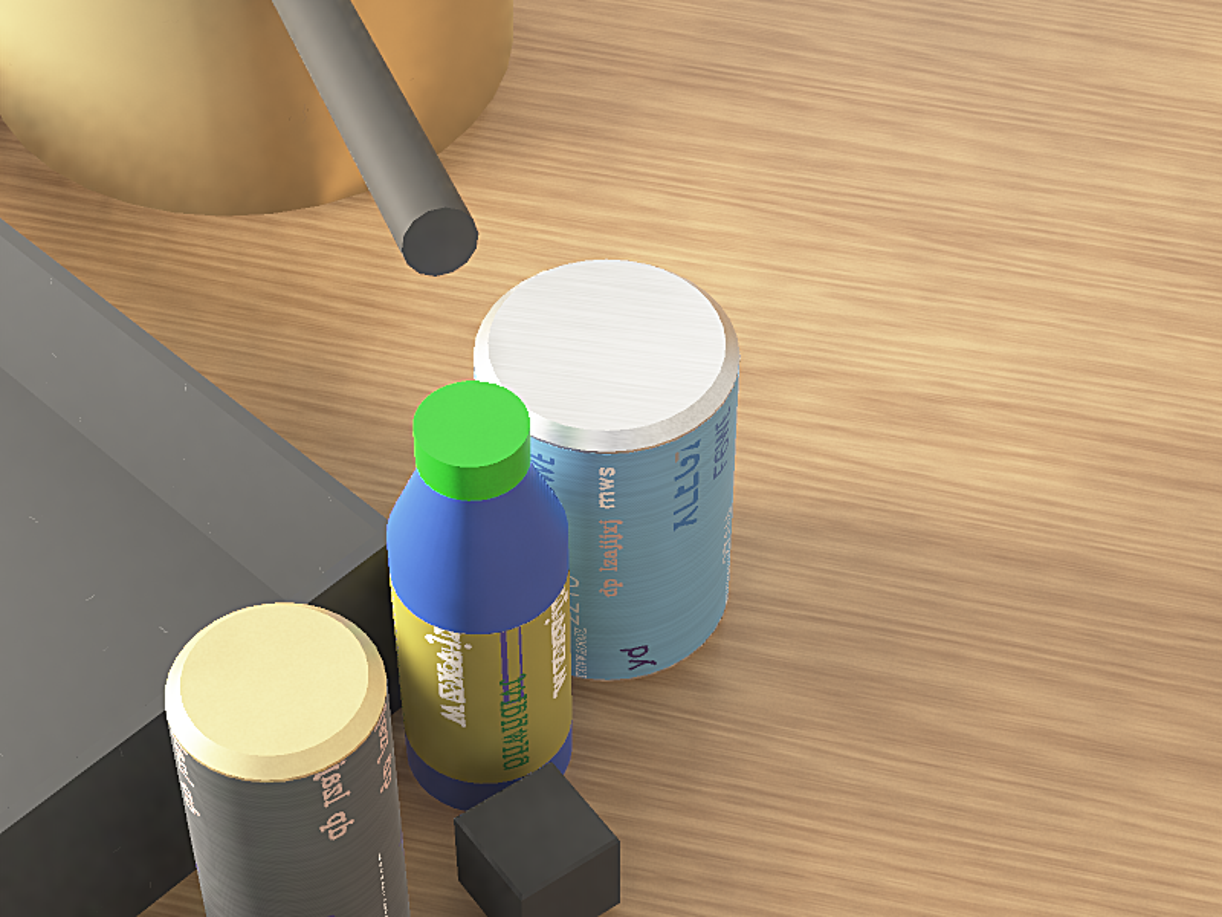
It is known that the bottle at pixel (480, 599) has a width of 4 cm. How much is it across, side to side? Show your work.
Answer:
Physical size = 4.0 cm (given)
So the width is 4.0 cm.
